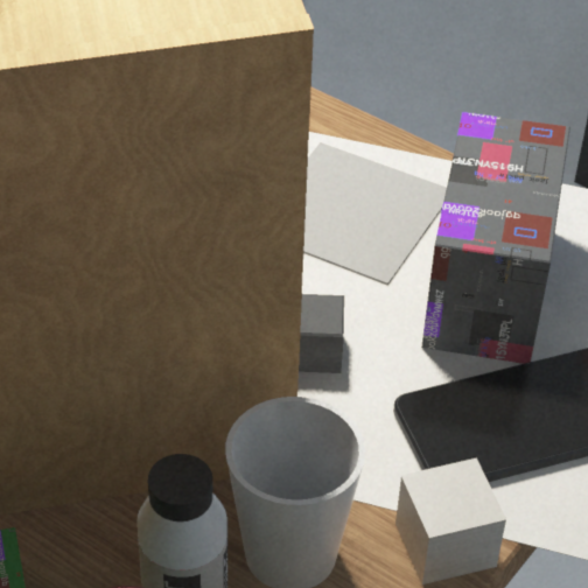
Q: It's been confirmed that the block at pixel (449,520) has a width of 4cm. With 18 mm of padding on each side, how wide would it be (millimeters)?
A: 76 mm
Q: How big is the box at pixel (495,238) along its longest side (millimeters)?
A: About 101 mm
